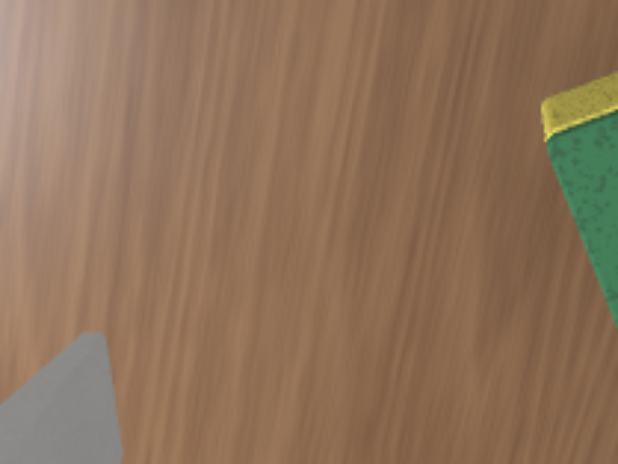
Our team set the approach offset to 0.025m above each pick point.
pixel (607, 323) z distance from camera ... 0.32m
